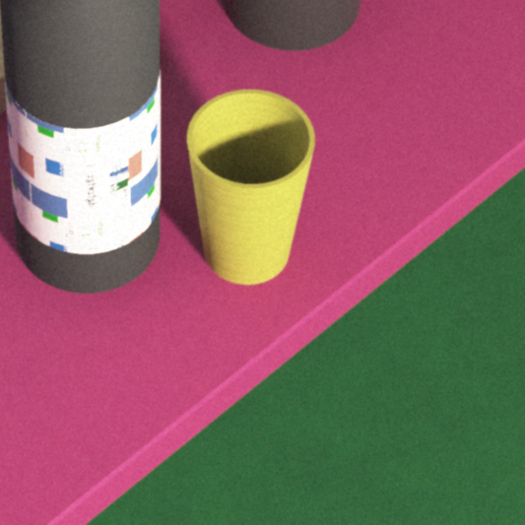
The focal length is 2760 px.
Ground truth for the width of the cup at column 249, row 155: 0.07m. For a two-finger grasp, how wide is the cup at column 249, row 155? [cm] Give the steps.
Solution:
Actual size ≈ 7.0 cm, as given
No estimate is needed, so the answer is 7.0 cm.
